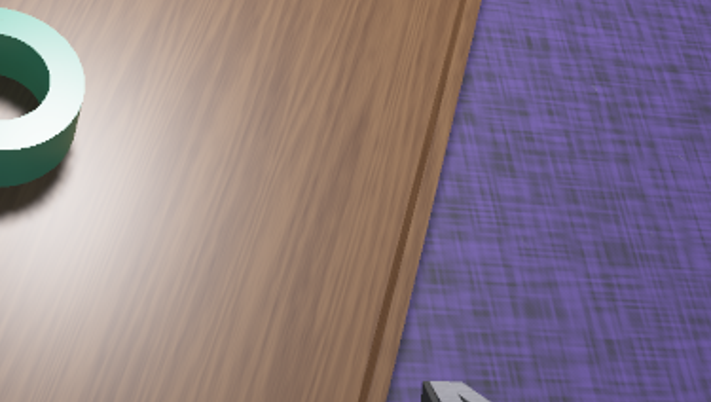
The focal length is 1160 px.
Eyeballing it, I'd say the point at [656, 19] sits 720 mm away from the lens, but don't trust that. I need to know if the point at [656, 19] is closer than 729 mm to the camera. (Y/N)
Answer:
Y.
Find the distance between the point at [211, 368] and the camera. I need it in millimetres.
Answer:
321 mm.
